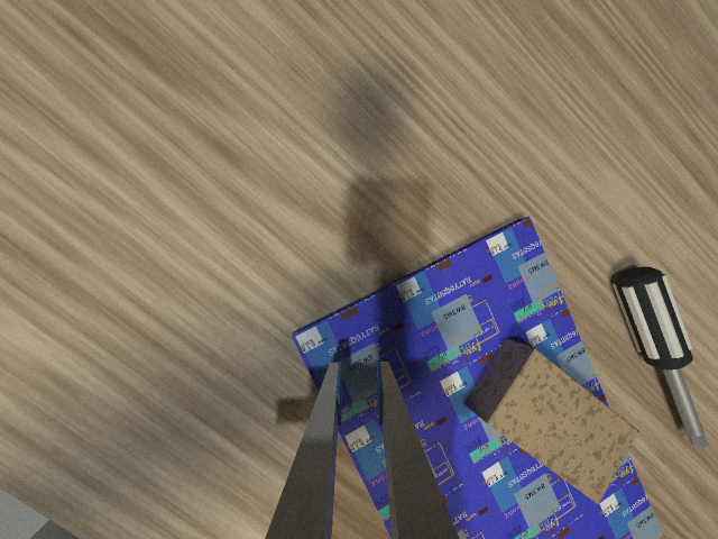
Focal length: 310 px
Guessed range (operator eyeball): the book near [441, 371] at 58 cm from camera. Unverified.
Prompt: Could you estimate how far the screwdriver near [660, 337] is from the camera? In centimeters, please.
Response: Approx. 19.6 centimeters

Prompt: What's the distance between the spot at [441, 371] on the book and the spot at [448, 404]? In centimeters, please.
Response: Approx. 2 centimeters

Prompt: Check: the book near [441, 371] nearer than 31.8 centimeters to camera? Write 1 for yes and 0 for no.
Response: 1

